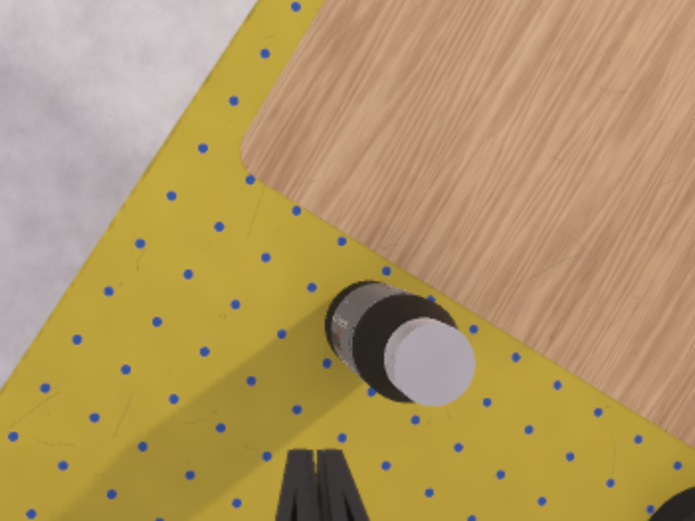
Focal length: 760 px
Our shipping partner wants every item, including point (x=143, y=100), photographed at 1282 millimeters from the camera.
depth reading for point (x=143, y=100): 1003 millimeters
